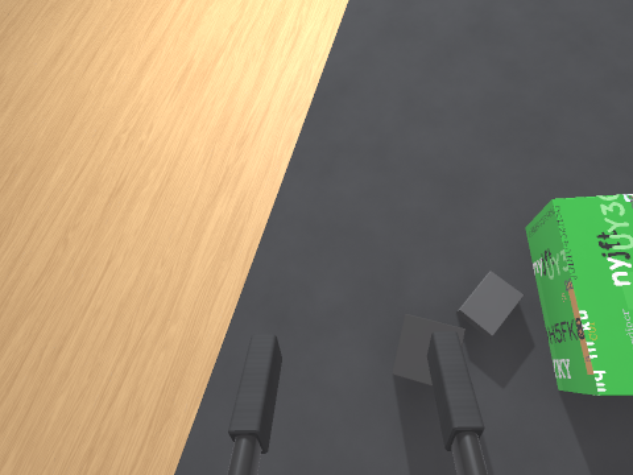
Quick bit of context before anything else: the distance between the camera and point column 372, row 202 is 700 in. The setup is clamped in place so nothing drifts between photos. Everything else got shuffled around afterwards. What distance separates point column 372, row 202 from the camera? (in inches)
It looks closer to 13 in, so I'd double-check that 700 in.
